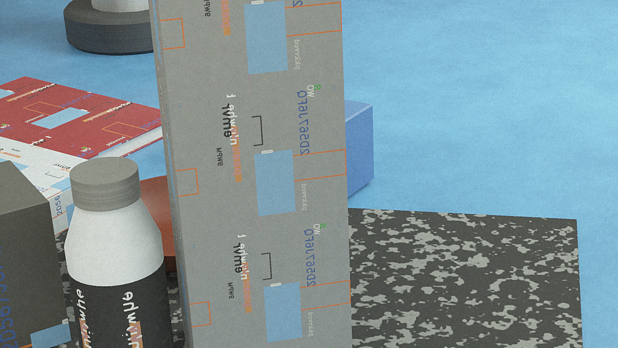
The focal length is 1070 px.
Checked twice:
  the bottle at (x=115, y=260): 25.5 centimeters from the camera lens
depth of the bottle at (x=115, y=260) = 25.5 centimeters
